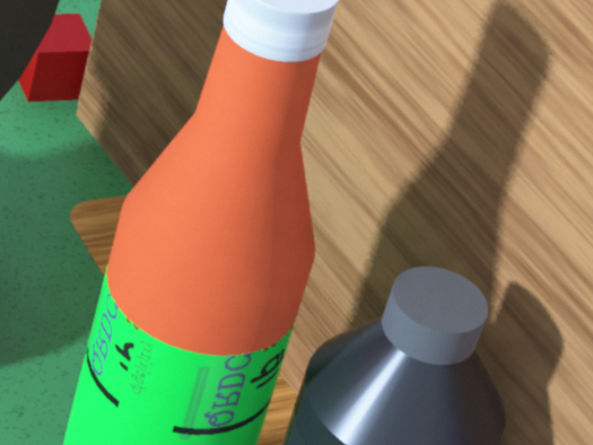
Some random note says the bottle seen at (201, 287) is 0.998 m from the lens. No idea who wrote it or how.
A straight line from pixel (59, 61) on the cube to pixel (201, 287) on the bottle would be 0.293 m long.
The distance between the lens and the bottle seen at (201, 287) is 0.765 m.
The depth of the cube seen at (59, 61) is 1.038 m.
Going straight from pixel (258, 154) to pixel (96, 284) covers 0.233 m.
